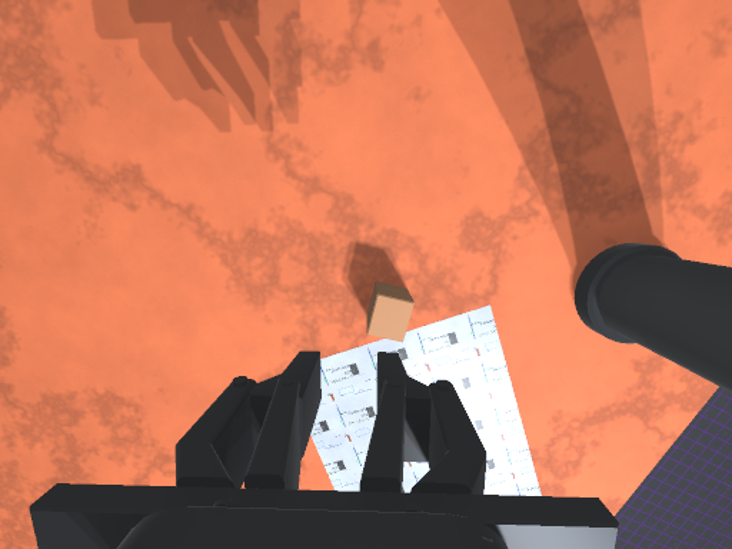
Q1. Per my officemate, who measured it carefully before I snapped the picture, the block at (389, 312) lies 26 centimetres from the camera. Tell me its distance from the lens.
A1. 26 centimetres

